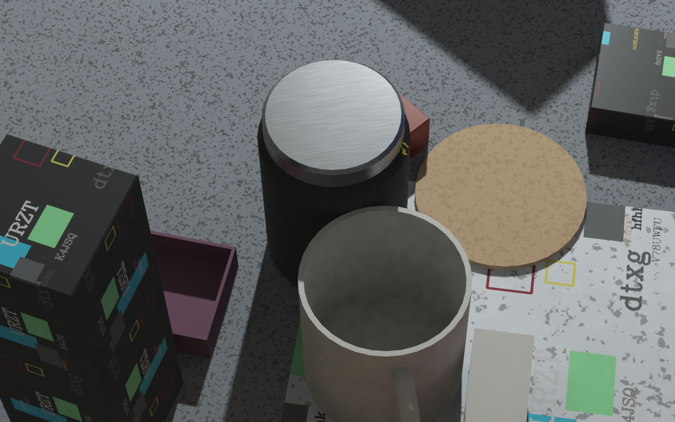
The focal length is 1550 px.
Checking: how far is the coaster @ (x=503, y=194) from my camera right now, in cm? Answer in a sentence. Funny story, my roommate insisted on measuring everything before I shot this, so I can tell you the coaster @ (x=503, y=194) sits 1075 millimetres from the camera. It's 107.5 cm away.
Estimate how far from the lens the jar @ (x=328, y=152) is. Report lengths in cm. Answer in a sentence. The depth is 92.2 cm.
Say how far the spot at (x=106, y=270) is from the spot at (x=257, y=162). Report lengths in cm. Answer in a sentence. It comes to 31.2 cm.
